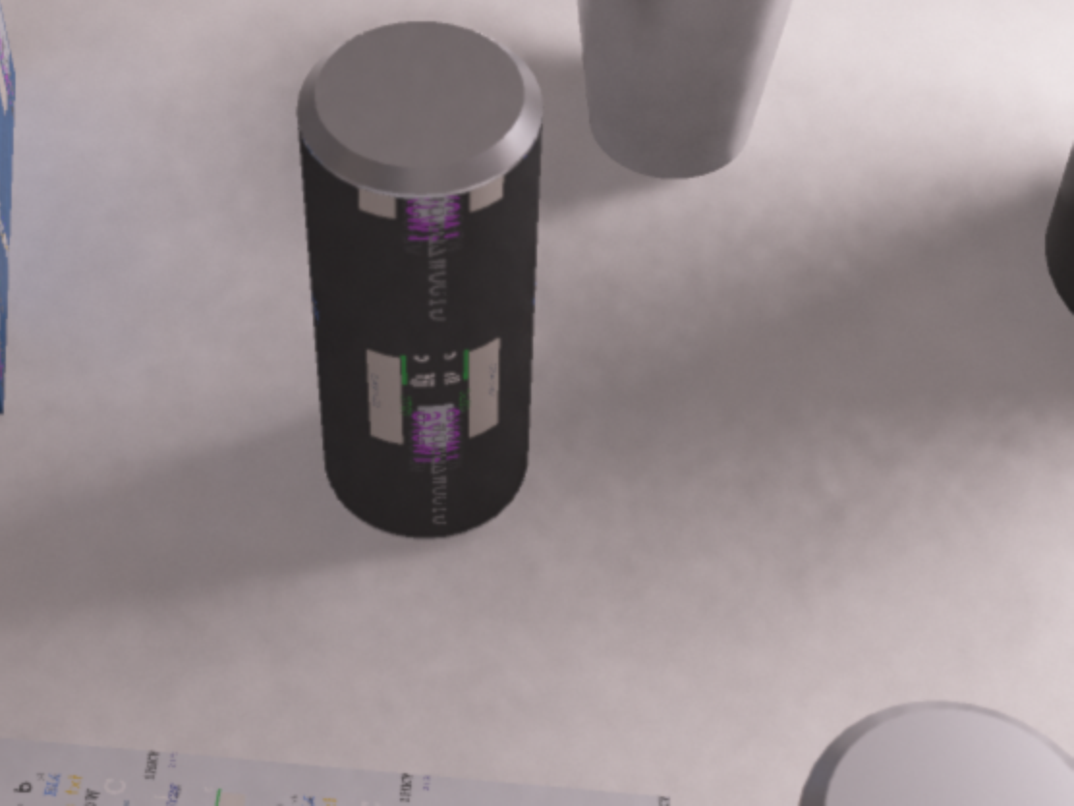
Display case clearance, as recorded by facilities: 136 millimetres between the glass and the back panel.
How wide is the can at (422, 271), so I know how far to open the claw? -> 51 millimetres wide.
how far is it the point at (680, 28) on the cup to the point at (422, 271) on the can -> Looks like 145 millimetres.
